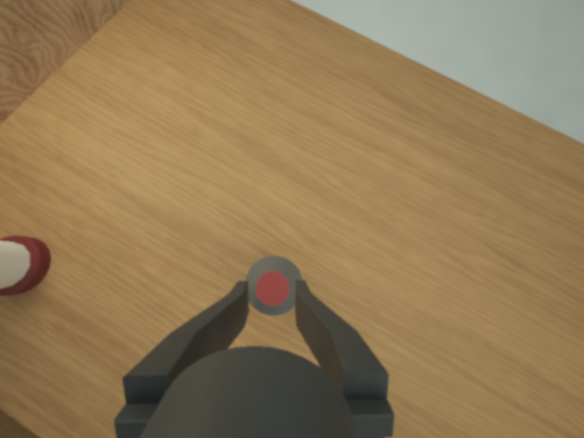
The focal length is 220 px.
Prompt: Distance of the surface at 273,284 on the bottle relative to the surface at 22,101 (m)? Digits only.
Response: 0.597

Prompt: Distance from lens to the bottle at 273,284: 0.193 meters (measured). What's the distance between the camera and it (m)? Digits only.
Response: 0.193

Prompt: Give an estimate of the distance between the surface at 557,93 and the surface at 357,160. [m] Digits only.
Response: 2.176

